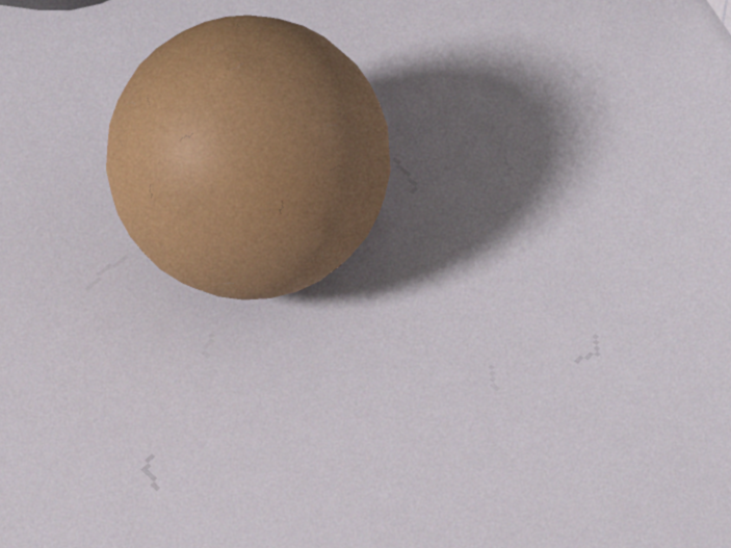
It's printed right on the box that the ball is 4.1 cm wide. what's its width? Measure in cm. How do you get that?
Physical size = 4.1 cm, as given
So the width is 4.1 cm.
